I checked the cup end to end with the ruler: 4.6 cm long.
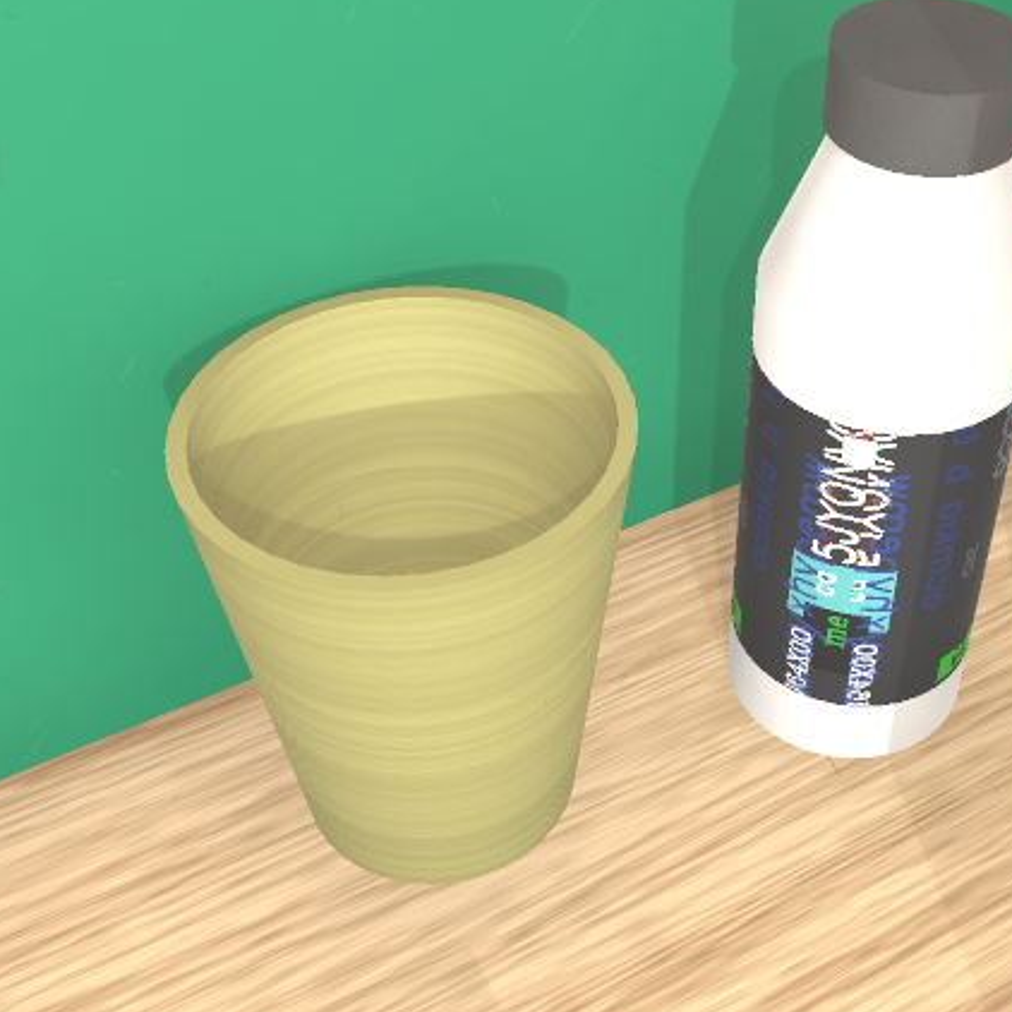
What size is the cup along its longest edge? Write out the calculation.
Real size ≈ 4.6 cm (from the question)
No estimate is needed, so the answer is 4.6 cm.
